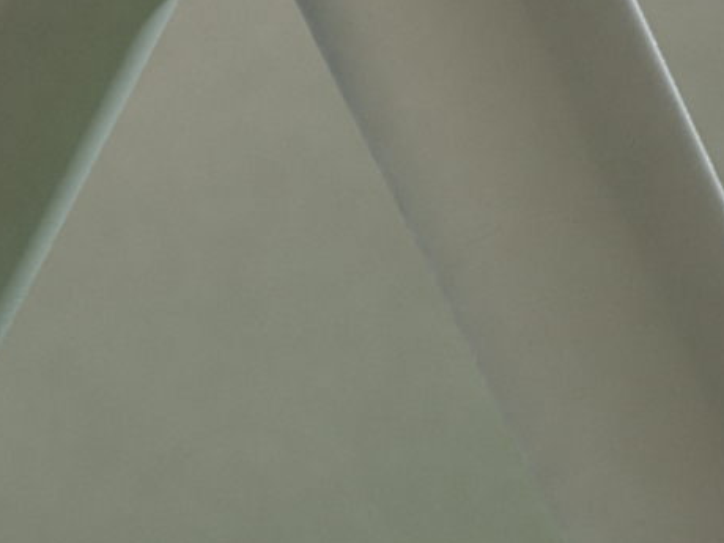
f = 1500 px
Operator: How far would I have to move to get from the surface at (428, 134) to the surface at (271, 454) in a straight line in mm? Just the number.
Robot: 435
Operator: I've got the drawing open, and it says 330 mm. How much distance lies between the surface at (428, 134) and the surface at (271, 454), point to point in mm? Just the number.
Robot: 330
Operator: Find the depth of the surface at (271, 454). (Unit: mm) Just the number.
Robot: 522
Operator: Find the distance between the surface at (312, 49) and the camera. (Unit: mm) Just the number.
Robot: 474
